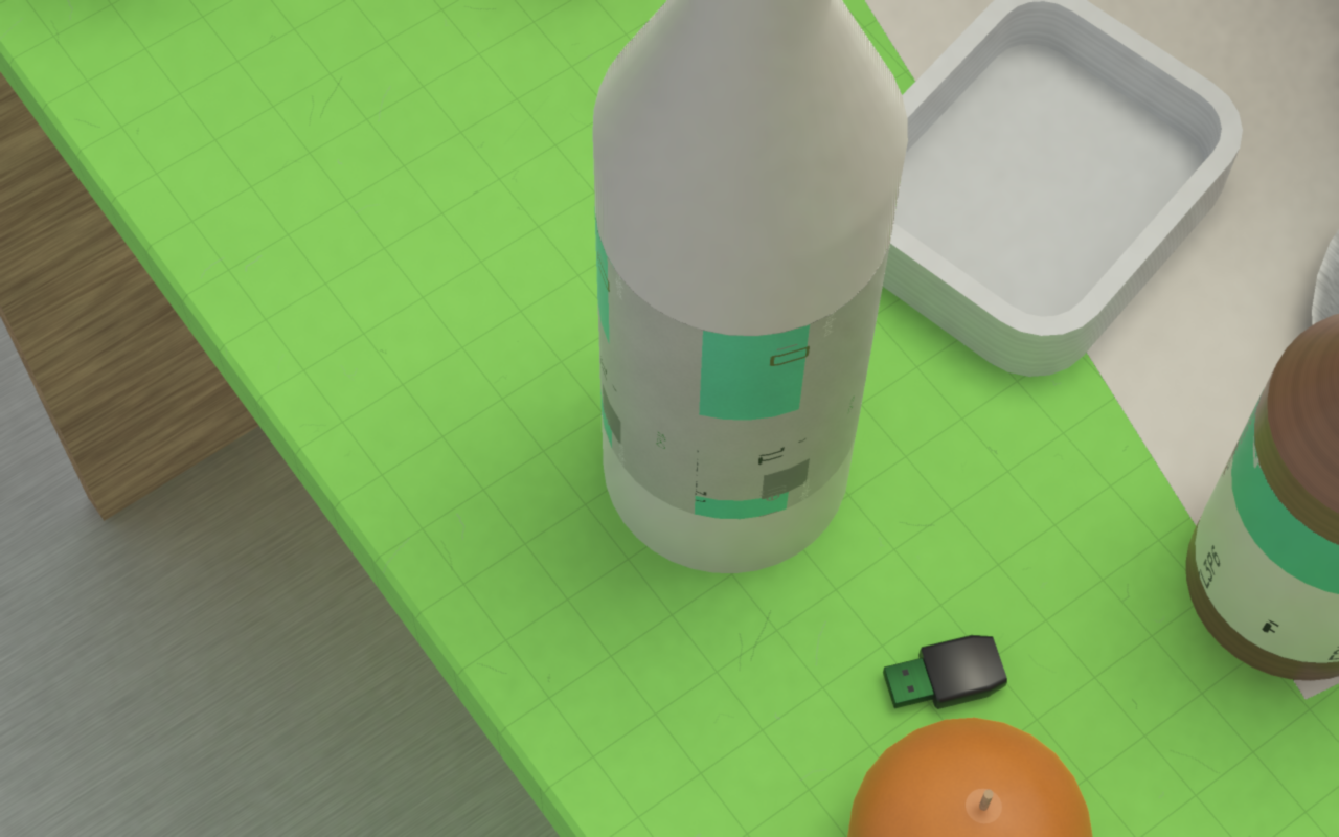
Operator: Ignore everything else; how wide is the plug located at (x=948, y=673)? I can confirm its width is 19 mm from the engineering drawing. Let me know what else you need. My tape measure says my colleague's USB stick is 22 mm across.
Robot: 19 mm
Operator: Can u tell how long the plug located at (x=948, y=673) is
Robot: approx. 34 mm
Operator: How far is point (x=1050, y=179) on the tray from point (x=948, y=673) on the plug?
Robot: approx. 179 mm
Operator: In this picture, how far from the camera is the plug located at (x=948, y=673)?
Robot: approx. 719 mm
